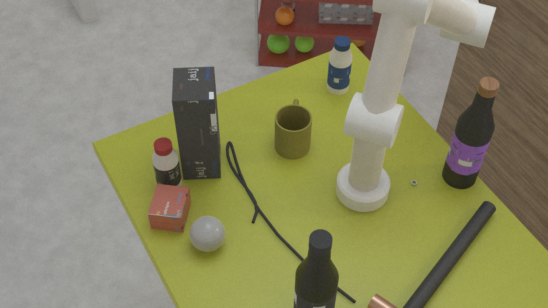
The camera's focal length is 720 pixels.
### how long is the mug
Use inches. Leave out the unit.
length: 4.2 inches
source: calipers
4.2

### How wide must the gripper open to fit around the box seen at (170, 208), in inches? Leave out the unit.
2.5

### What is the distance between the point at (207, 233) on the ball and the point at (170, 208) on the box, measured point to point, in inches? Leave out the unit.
3.4

